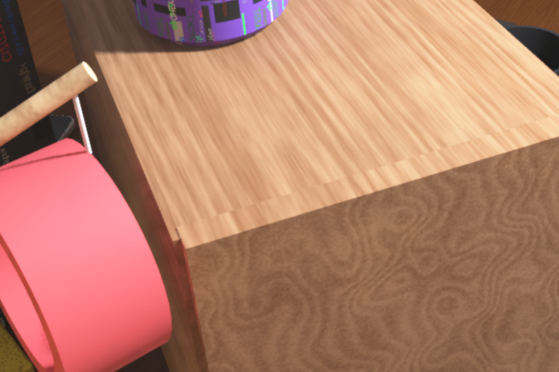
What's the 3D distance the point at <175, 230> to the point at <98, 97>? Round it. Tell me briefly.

That's roughly 21 cm.

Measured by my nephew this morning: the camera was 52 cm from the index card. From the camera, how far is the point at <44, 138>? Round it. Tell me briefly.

Approximately 69 cm.

